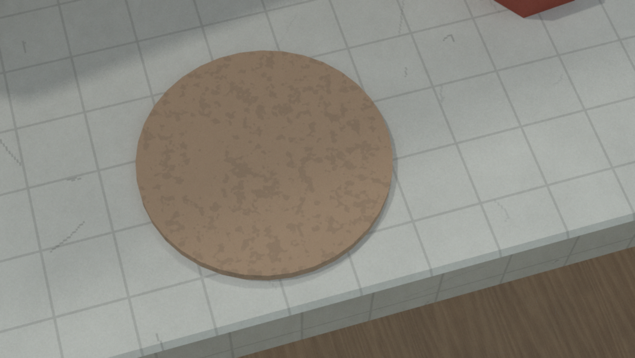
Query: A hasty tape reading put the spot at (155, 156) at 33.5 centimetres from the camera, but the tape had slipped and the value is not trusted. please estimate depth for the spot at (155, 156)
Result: Around 39.9 centimetres.
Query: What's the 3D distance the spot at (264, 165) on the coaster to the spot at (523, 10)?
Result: The distance is about 11.7 centimetres.
